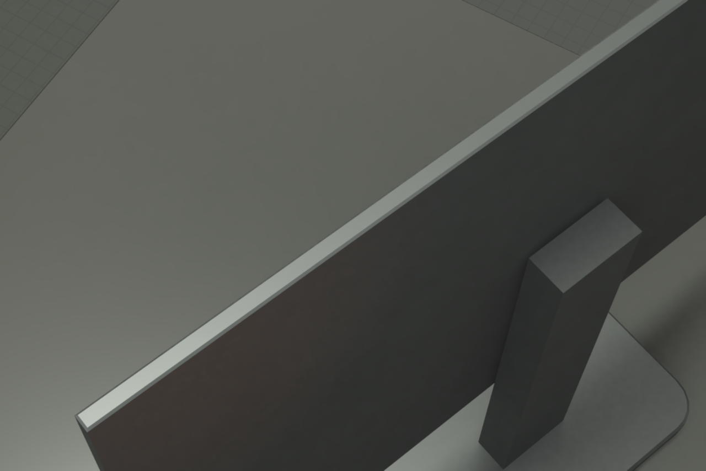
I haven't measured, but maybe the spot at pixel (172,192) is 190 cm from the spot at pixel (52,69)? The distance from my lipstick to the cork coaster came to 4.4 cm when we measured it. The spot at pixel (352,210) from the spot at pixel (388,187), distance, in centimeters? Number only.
3.3
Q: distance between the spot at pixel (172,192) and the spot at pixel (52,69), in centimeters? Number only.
93.8
